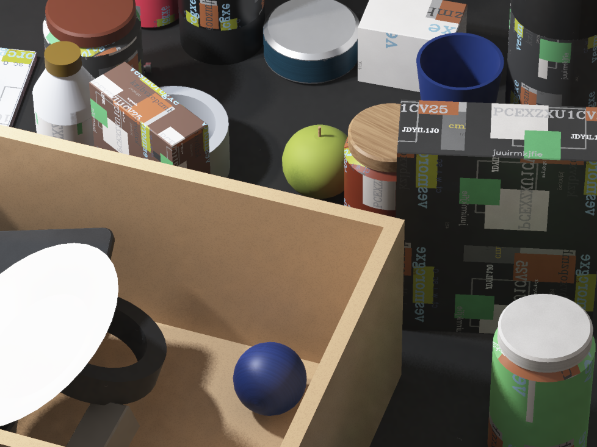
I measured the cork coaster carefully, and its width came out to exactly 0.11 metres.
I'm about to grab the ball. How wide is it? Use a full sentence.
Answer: The true width of the ball is 0.06 metres.
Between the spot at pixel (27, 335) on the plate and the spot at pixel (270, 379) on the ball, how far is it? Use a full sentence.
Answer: The straight-line distance between the spot at pixel (270, 379) on the ball and the spot at pixel (27, 335) on the plate is 0.19 metres.
